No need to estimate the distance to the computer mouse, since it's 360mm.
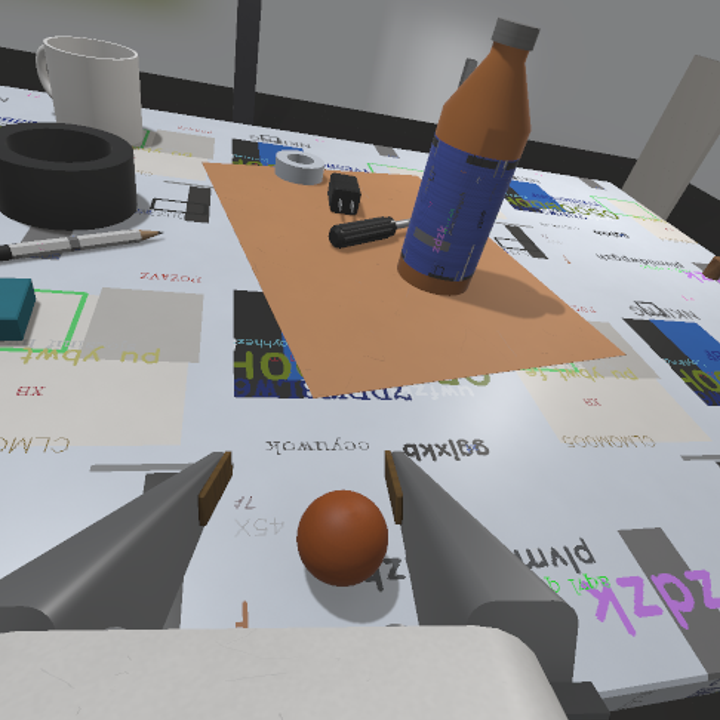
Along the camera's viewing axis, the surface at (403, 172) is 687mm out.
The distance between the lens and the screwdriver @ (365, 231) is 475mm.
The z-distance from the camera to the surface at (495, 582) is 72mm.
